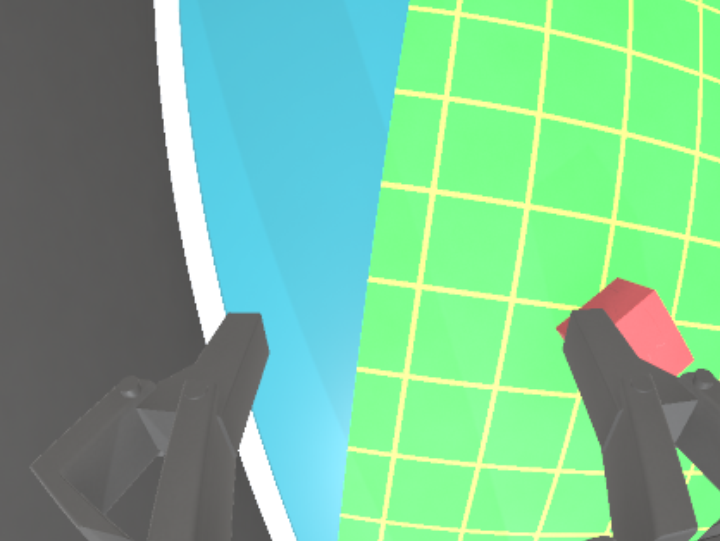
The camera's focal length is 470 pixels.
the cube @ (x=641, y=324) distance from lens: 0.14m
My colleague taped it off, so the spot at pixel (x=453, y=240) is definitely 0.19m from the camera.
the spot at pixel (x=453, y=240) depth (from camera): 0.19m
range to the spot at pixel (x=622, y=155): 0.176m
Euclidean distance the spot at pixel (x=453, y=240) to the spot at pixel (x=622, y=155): 0.084m
